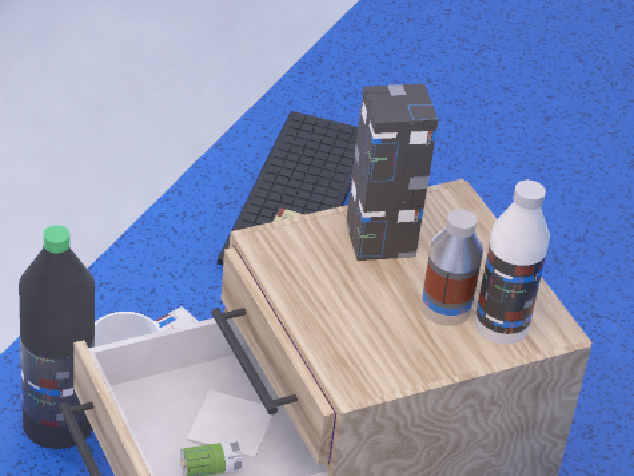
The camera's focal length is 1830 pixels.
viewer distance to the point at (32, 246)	3.7 metres.
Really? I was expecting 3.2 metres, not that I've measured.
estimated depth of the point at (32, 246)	3.7 metres.
